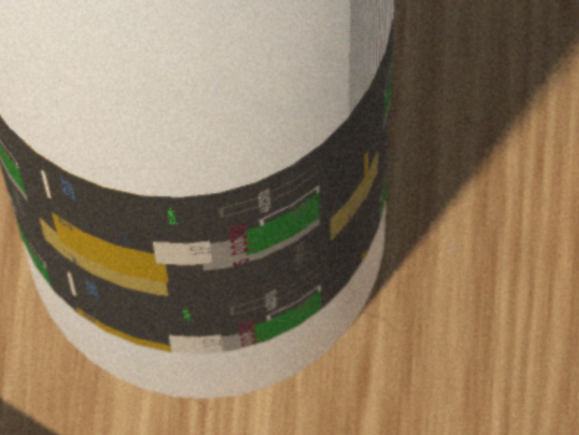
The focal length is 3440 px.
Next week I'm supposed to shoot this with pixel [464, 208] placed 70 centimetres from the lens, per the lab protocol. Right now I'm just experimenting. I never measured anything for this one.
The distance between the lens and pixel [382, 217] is 80.2 centimetres.
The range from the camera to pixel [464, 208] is 83.9 centimetres.
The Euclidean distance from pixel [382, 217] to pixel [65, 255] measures 9 centimetres.
